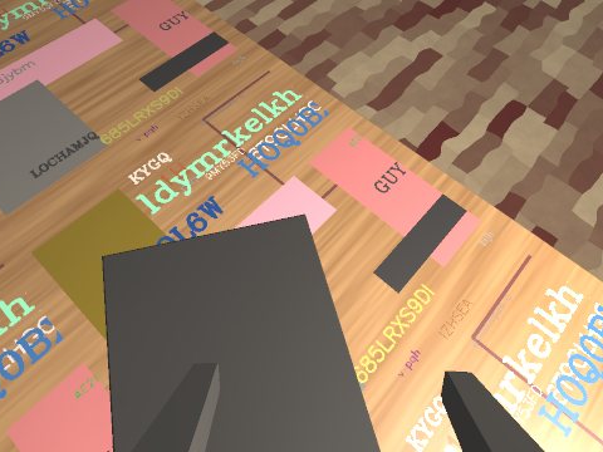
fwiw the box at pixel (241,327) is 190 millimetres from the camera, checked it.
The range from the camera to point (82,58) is 388 millimetres.
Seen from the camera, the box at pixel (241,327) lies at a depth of 190 millimetres.
